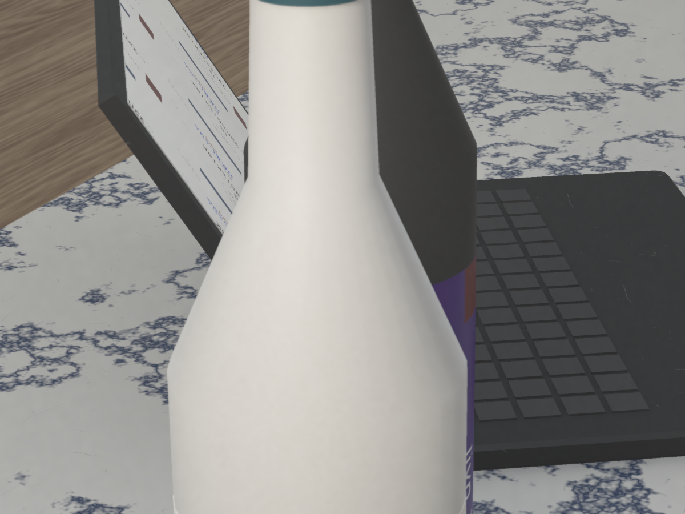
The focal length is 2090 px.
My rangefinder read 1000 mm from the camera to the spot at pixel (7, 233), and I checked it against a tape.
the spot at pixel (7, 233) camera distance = 1000 mm
